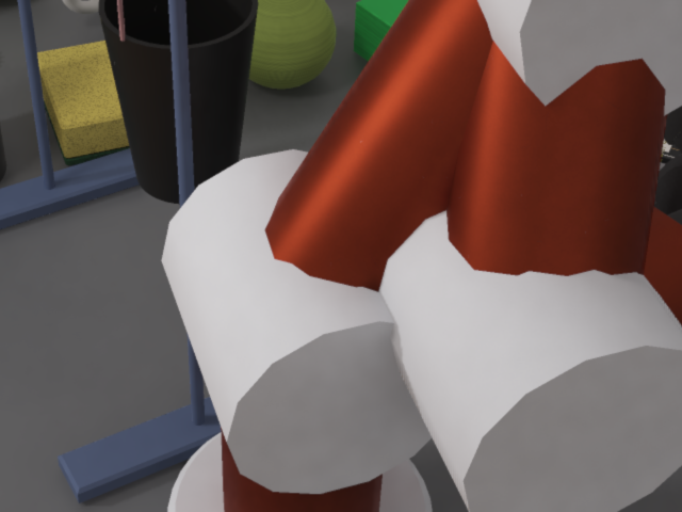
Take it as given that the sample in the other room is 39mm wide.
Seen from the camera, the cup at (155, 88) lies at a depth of 697mm.
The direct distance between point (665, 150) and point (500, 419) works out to 517mm.
